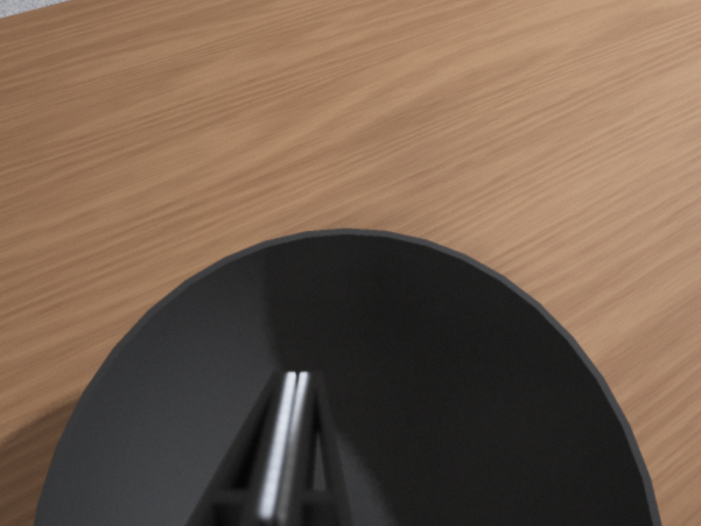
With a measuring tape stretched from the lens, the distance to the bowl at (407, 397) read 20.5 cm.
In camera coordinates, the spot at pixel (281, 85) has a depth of 30.1 cm.
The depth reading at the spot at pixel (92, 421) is 14.7 cm.
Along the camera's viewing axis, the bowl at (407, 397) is 20.5 cm out.
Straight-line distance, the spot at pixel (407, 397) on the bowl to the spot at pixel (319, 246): 8.5 cm.
